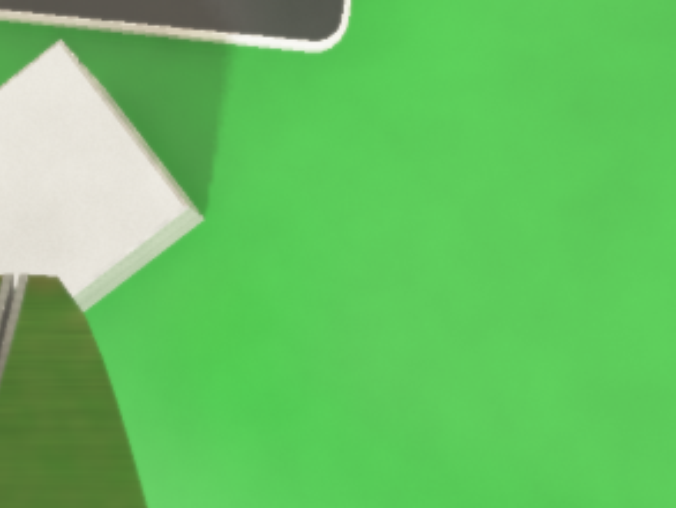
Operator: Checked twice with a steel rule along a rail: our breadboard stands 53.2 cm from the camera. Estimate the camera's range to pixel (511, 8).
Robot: 32 cm
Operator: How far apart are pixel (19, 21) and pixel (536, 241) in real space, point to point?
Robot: 18.5 cm
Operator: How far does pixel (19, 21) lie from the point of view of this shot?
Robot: 30.4 cm
